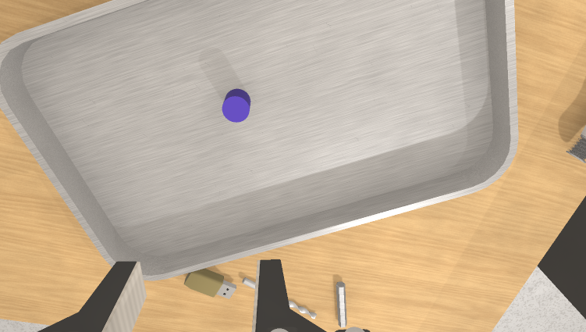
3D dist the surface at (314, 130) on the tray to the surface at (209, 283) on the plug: 14.2 cm
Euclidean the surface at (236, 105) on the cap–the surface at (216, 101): 2.1 cm
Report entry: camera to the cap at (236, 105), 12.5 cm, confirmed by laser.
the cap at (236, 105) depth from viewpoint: 12.5 cm
